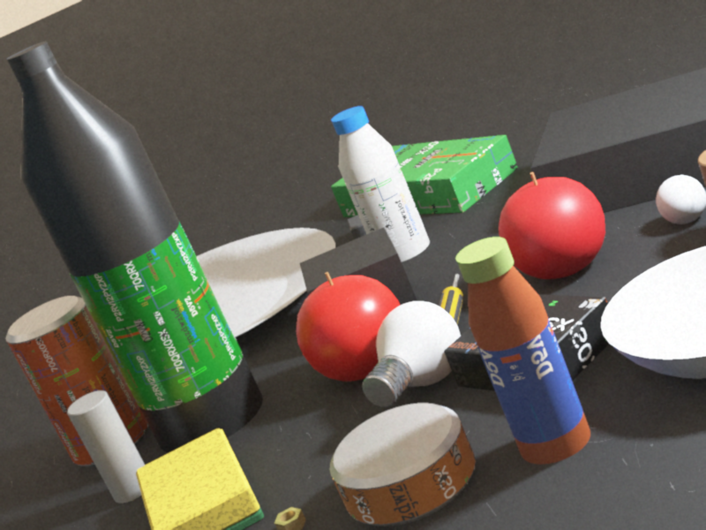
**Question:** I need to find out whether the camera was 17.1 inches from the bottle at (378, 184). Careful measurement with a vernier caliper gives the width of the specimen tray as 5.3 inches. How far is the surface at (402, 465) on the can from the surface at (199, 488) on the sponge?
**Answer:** approximately 6.3 inches

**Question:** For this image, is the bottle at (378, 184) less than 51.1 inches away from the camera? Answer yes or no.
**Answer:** yes

